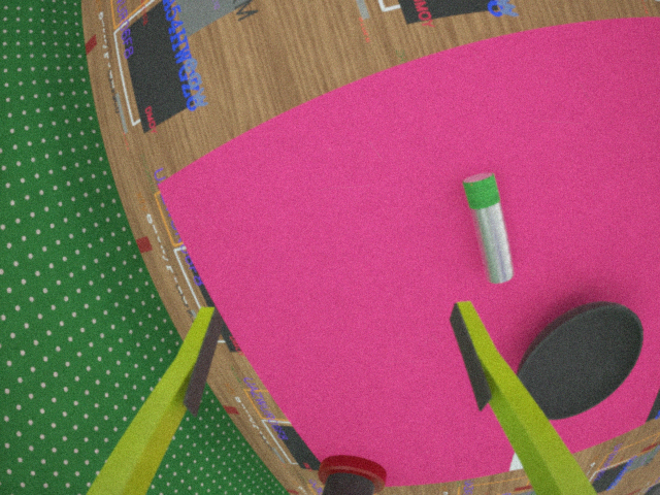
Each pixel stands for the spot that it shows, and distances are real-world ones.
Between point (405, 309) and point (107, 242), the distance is 386 millimeters.
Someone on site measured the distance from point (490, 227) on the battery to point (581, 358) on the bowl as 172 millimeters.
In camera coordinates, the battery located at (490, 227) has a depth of 172 millimeters.
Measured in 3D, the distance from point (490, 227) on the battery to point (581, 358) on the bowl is 172 millimeters.
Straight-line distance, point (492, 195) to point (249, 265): 189 millimeters.
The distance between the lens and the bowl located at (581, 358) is 202 millimeters.
